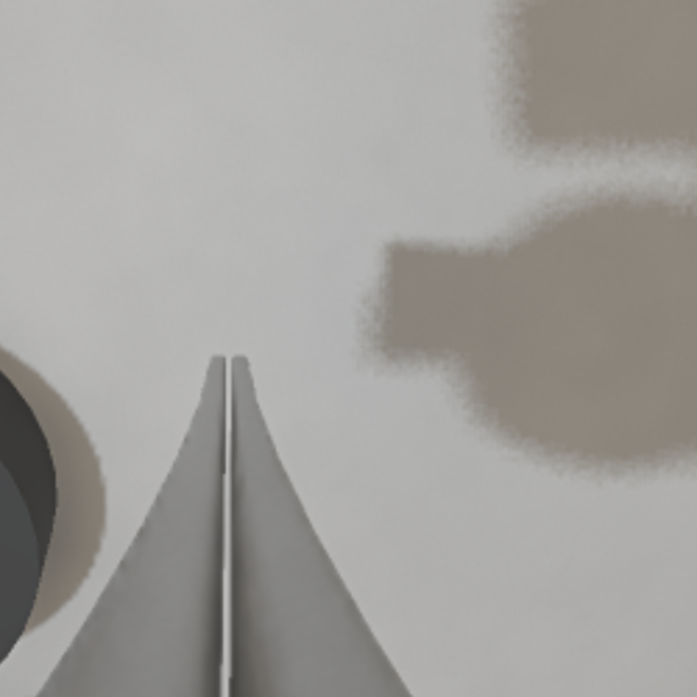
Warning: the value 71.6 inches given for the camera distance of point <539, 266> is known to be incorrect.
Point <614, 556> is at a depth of 9.2 inches.
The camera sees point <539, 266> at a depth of 7.4 inches.
